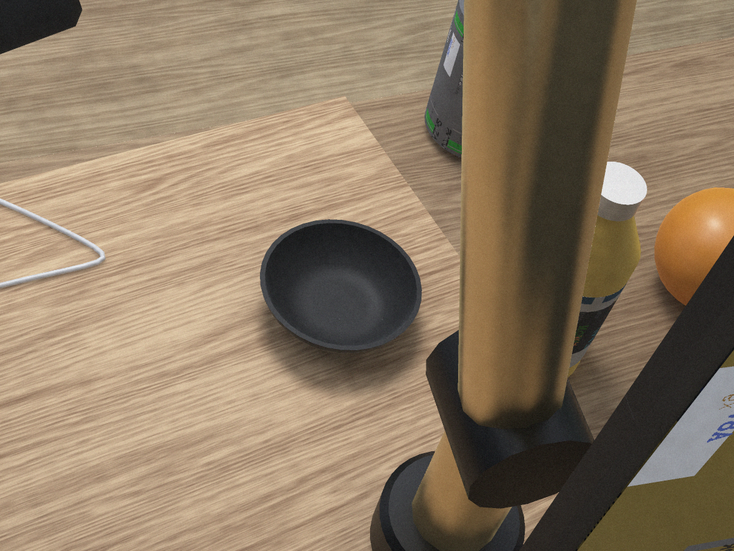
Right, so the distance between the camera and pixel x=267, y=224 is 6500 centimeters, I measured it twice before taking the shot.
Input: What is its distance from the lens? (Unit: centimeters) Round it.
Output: I think there's been a mix-up: it looks like 70 centimeters, not 6500 centimeters.
